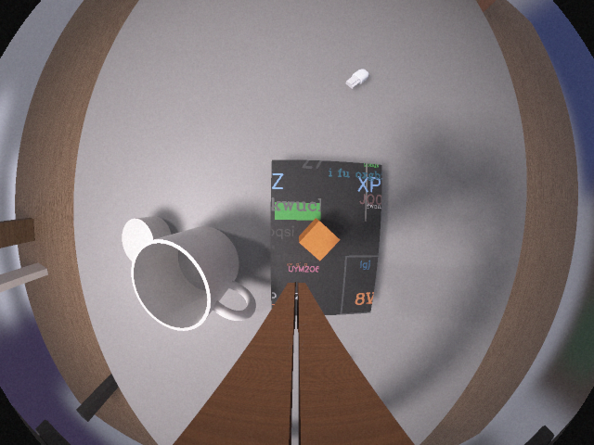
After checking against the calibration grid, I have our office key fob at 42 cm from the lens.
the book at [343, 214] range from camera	21.4 cm
